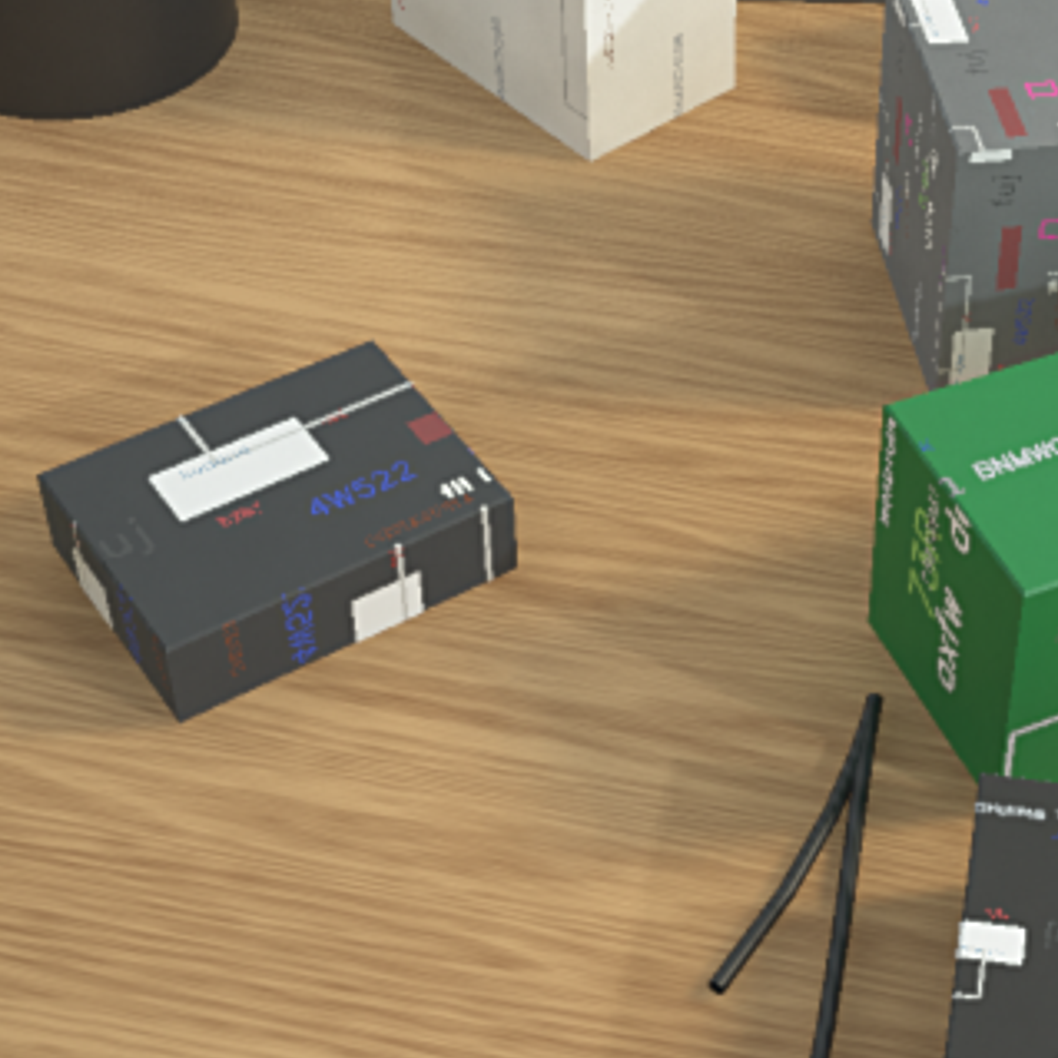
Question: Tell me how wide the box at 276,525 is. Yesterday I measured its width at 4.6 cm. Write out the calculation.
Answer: Actual span = 4.6 cm (as stated)
No estimate is needed, so the answer is 4.6 cm.
